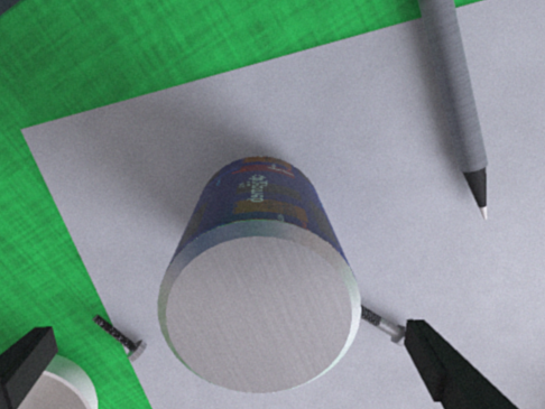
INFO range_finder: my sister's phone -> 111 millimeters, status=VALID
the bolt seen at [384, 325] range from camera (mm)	262
